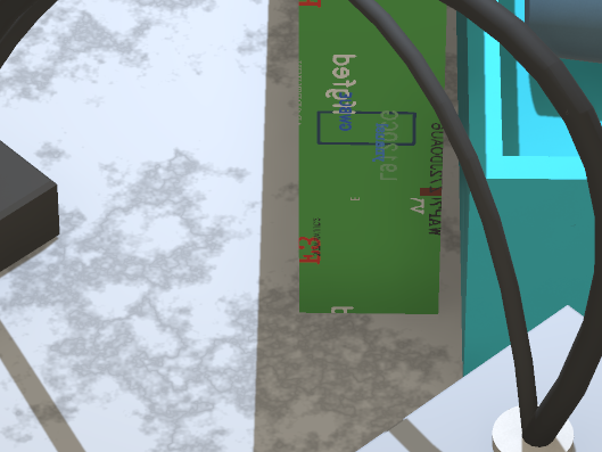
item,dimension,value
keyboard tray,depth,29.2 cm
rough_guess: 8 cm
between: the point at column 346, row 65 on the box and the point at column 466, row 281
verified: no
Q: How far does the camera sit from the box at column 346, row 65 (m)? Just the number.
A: 1.84
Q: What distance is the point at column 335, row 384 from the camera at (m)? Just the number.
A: 1.9
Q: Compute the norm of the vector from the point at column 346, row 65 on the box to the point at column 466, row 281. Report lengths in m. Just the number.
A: 0.1
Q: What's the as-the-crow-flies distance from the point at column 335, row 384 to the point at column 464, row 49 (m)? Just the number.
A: 0.14
